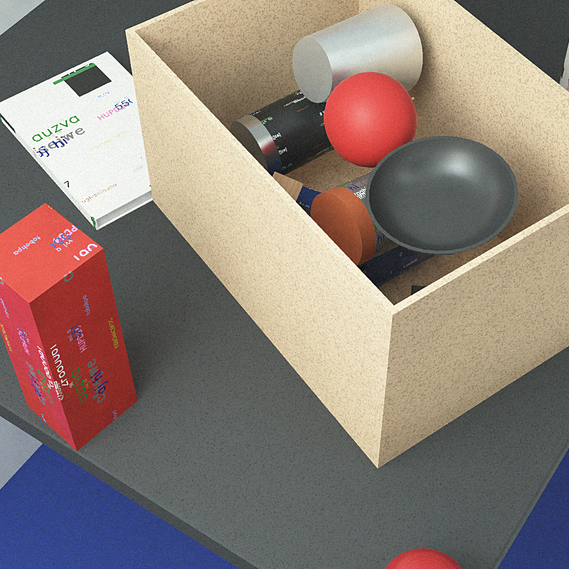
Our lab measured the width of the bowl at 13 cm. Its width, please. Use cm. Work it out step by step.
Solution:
True size = 13.0 cm (as stated)
Answer: 13.0 cm
